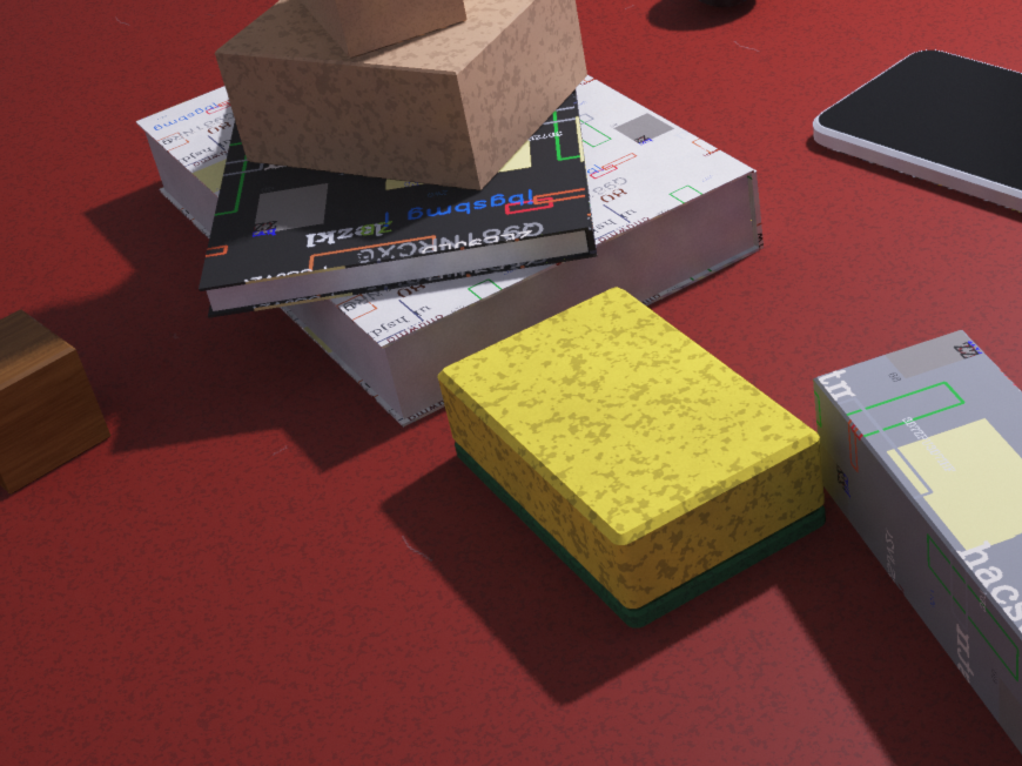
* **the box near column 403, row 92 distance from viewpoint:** 54 centimetres
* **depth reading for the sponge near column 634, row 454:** 45 centimetres
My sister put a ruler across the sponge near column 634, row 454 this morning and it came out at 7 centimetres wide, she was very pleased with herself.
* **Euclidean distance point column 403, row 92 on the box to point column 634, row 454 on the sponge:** 16 centimetres
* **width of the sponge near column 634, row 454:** 7 centimetres
